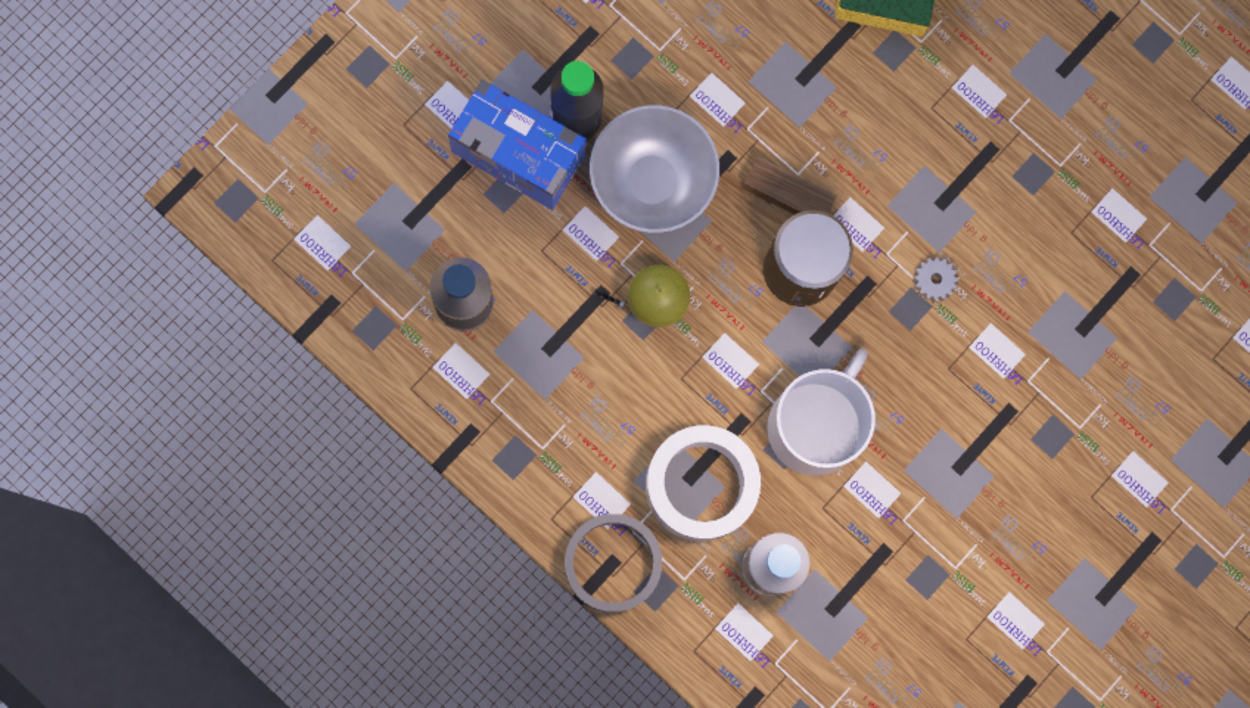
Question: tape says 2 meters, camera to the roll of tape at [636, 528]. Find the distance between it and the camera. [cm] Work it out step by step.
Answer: Distance ~ 200.0 cm, as given
No estimate is needed, so the answer is 200.0 cm.
